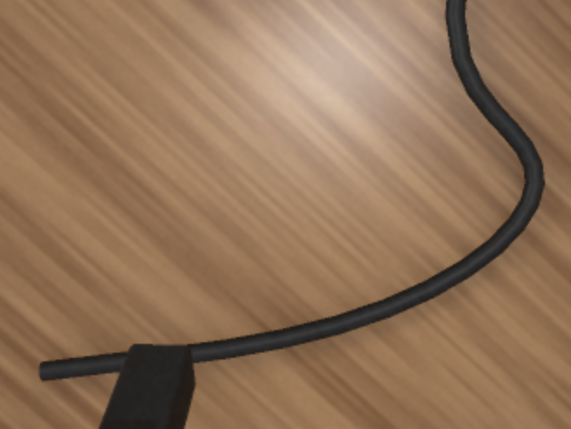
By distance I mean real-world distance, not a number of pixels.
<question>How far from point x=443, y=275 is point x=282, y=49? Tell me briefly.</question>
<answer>Around 78 mm.</answer>
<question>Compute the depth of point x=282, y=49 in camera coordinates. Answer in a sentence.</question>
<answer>Its depth is about 207 mm.</answer>
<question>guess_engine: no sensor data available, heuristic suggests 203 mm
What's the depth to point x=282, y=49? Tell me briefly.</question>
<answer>Somewhere near 207 mm.</answer>
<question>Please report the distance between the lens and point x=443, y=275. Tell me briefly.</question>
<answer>Around 206 mm.</answer>
